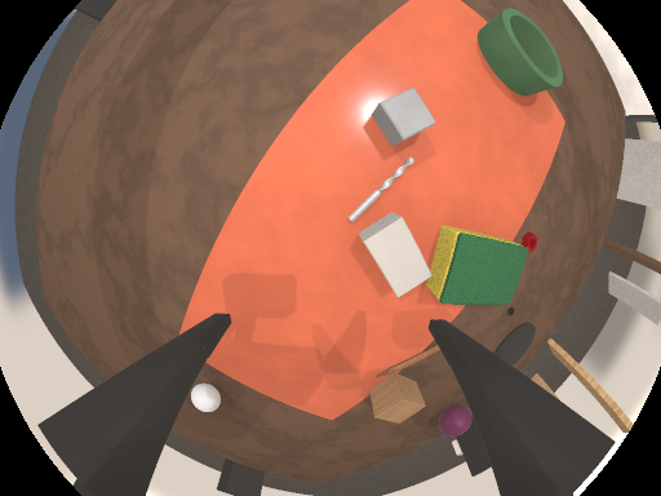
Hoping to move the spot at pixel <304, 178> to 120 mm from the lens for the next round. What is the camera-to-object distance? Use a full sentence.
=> The scene depth at the spot at pixel <304, 178> is 163 mm.
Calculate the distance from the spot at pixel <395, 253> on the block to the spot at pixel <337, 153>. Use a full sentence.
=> A straight line from the spot at pixel <395, 253> on the block to the spot at pixel <337, 153> would be 88 mm long.
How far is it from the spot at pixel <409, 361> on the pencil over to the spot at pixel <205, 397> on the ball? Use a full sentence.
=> A string stretched from the spot at pixel <409, 361> on the pencil to the spot at pixel <205, 397> on the ball would measure 257 mm.
